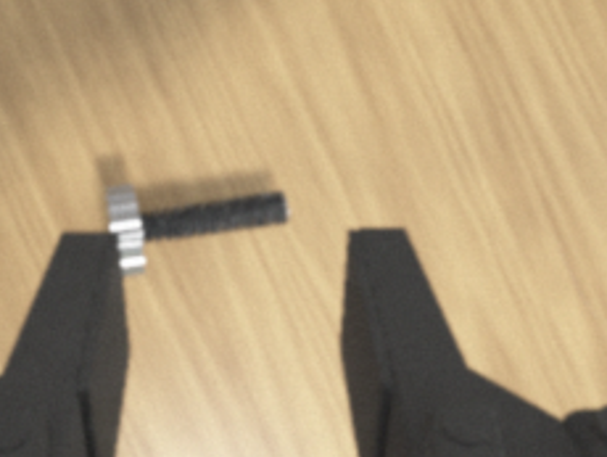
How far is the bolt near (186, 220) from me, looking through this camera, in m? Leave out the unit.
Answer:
0.247
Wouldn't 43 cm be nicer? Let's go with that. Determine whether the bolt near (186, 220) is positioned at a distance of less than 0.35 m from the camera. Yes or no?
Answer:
yes
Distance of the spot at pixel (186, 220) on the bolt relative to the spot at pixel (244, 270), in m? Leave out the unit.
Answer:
0.033
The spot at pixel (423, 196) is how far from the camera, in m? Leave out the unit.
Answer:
0.286
